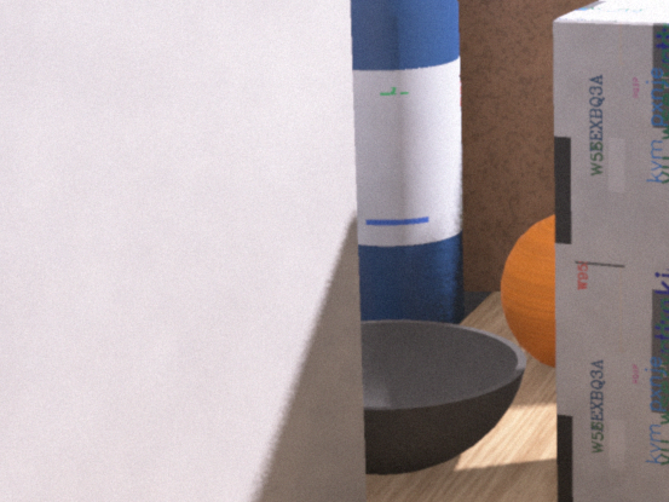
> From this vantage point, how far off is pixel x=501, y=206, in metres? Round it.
Pixel x=501, y=206 sits about 0.92 meters away.
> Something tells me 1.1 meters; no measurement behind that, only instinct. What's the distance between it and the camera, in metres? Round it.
Approximately 0.92 meters.
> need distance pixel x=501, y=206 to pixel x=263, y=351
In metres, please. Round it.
Looks like 0.33 meters.
